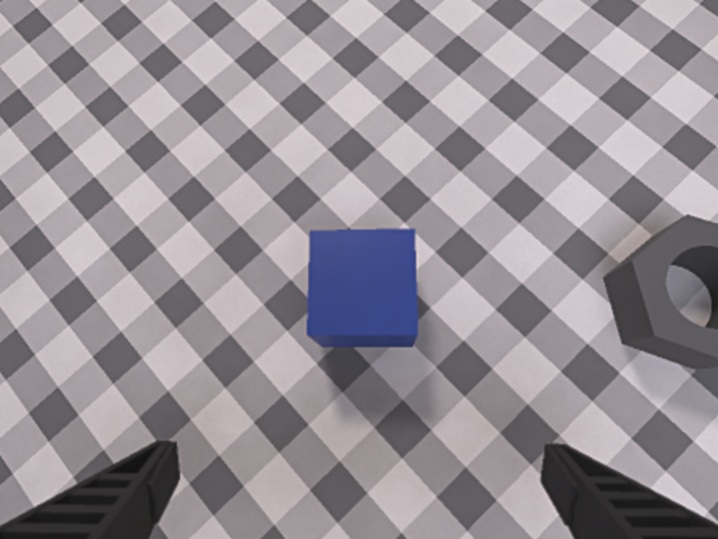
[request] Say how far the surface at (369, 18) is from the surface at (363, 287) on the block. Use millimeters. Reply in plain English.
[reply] Close to 120 mm.
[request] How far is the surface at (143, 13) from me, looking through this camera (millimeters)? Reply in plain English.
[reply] Maybe 204 mm.
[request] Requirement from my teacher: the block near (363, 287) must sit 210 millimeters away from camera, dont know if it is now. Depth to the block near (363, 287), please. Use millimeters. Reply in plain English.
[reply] 136 mm, roughly.
